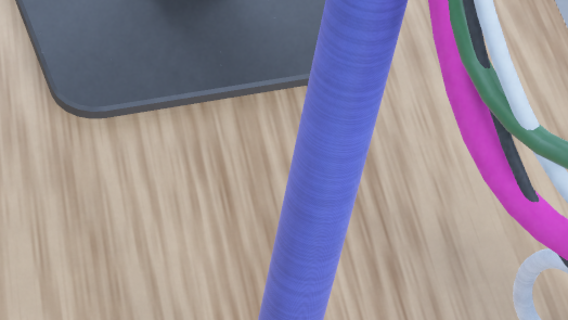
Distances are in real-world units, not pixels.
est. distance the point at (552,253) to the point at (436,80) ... 225 mm.
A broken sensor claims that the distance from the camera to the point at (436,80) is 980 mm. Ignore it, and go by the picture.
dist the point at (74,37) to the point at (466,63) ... 449 mm.
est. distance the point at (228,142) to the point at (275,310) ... 250 mm.
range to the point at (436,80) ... 955 mm.
